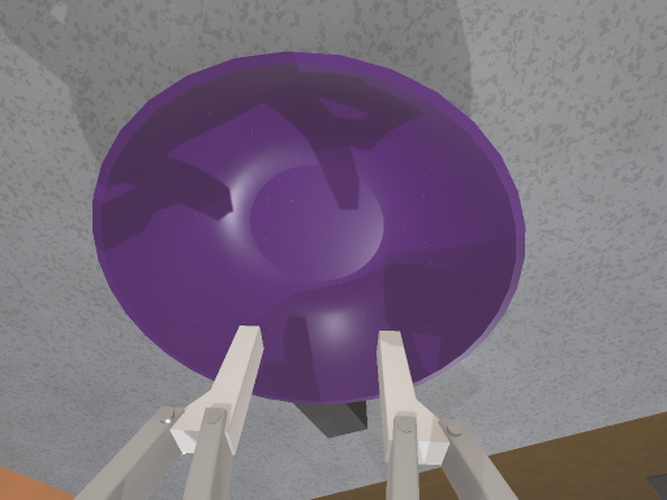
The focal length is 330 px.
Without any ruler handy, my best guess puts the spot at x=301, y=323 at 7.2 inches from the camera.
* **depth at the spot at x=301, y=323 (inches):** 7.5
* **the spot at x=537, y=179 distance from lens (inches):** 6.1
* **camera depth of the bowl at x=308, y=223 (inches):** 6.6
